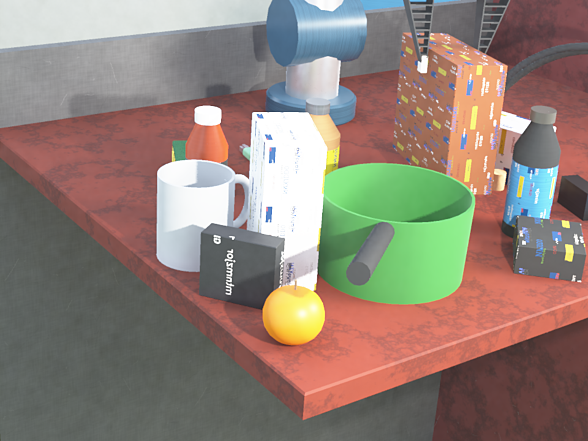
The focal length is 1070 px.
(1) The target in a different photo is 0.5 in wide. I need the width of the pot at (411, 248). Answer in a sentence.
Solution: I'd put it at 6.3 in.
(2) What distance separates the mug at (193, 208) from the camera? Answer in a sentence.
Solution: The mug at (193, 208) sits about 44.8 in away.
